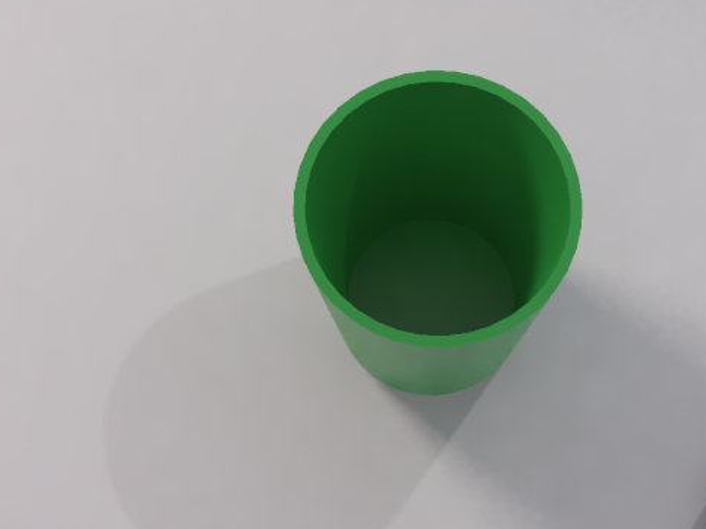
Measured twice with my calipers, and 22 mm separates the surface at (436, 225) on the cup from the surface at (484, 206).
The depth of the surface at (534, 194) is 1113 mm.
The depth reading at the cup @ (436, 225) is 1164 mm.
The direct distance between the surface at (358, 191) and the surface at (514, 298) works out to 56 mm.
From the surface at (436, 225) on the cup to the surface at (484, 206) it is 22 mm.
